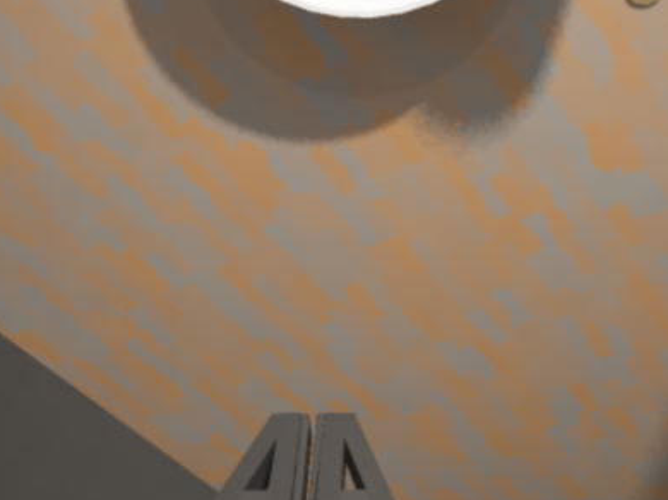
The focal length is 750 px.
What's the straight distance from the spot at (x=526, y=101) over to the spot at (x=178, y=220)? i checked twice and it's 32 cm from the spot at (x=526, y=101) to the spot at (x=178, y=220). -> 32 cm
